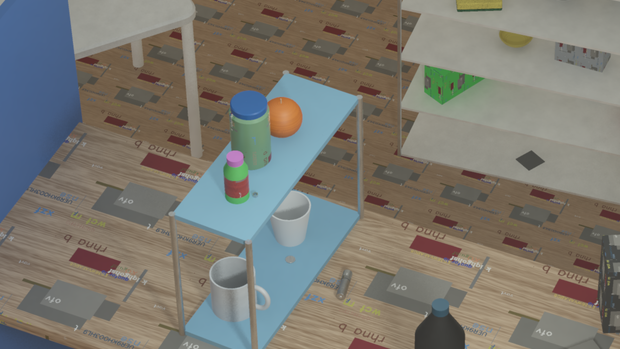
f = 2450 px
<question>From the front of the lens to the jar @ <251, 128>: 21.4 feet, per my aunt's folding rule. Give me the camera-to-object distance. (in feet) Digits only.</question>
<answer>21.4</answer>
